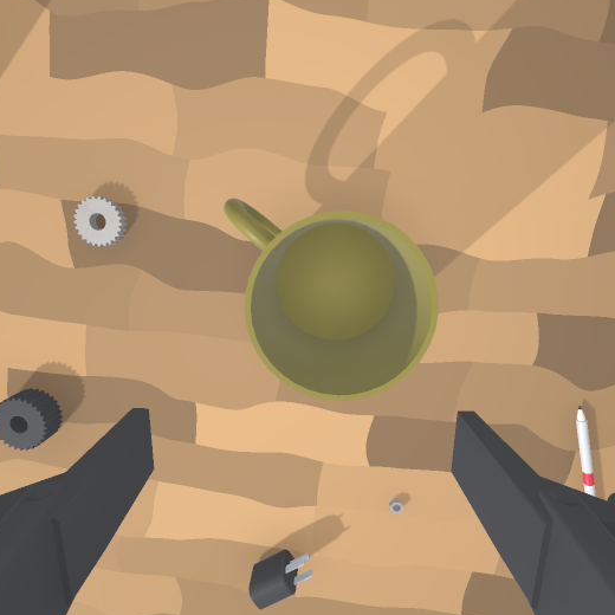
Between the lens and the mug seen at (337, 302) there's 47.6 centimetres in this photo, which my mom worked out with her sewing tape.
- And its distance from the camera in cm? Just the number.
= 47.6
